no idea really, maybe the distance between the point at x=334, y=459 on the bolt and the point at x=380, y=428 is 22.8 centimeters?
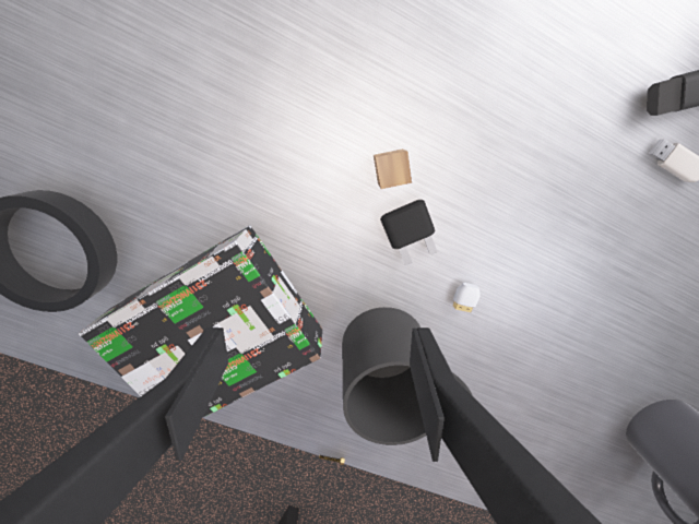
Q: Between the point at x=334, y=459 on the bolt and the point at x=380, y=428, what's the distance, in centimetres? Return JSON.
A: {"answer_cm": 12.9}
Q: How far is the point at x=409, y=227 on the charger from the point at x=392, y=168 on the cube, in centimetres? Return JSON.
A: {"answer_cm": 5}
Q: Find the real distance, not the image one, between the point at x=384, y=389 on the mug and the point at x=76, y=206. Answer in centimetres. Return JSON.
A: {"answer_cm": 29.2}
